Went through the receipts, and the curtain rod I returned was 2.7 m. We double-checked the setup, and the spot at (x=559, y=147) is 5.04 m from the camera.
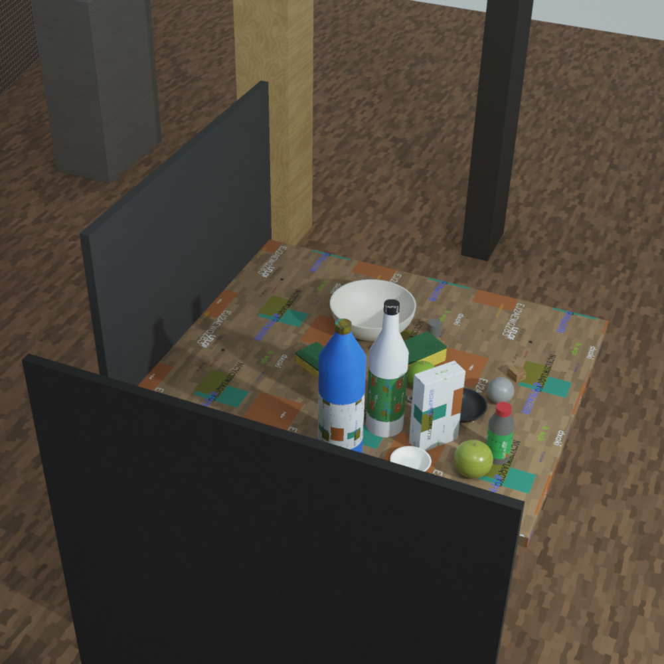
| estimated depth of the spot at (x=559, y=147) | 5.04 m |
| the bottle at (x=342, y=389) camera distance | 1.98 m |
